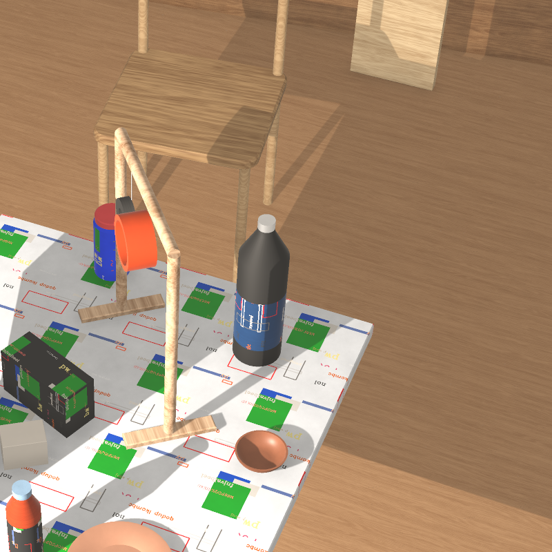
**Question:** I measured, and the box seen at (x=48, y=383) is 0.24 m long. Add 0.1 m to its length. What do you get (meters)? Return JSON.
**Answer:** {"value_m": 0.34}

